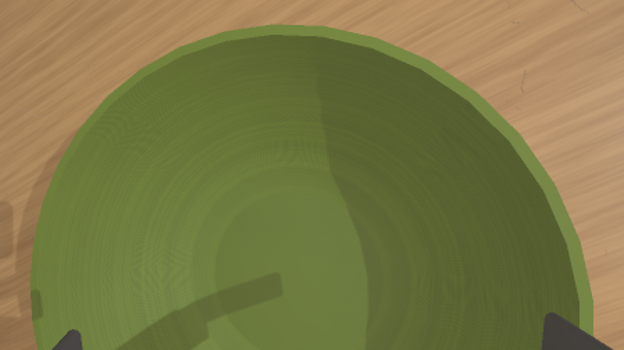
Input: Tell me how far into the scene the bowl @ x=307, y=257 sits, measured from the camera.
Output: about 17.7 centimetres
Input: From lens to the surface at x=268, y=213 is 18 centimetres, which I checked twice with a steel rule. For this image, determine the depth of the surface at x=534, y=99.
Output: about 16.9 centimetres
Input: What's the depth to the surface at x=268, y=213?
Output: 18 centimetres
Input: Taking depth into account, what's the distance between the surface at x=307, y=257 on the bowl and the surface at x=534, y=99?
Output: about 10.4 centimetres
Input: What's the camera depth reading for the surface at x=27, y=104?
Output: about 20.5 centimetres
